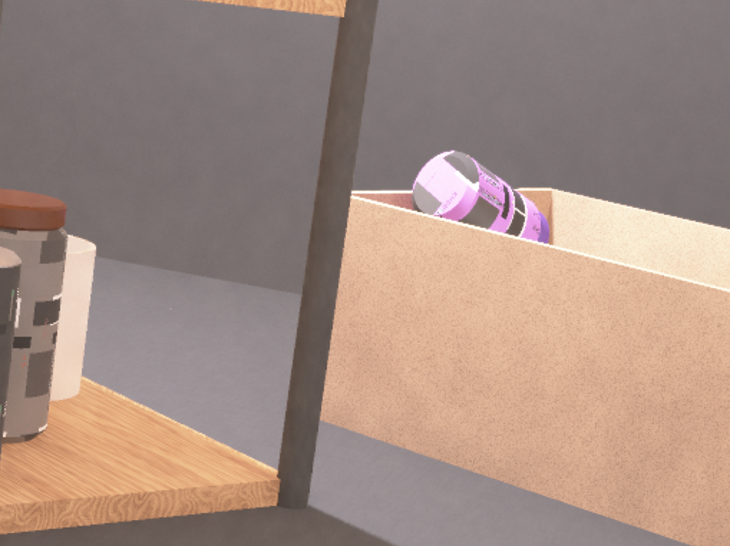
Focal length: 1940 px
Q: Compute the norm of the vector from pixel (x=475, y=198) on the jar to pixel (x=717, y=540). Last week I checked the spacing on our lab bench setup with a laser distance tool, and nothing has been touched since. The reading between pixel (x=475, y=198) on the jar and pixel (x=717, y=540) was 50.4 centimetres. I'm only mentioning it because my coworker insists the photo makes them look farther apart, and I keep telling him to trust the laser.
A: 50.4 centimetres
